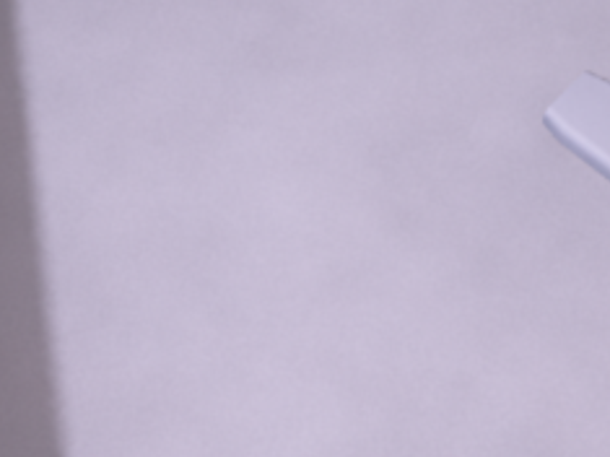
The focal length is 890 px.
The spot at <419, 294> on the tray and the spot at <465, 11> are 0.08 m apart.
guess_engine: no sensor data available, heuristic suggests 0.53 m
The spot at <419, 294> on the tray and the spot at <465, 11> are 0.08 m apart.
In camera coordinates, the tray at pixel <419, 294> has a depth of 0.2 m.
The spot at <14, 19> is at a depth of 0.24 m.
